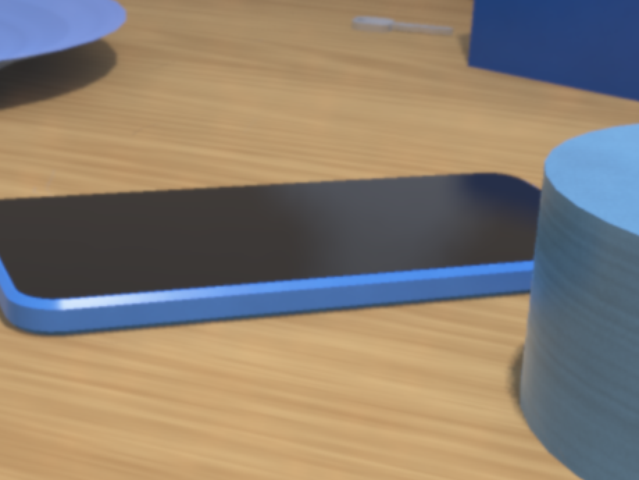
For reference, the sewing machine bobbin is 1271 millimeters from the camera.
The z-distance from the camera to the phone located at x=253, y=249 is 341 millimeters.
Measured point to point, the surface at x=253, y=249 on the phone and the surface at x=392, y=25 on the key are 356 millimeters apart.
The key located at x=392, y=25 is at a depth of 678 millimeters.
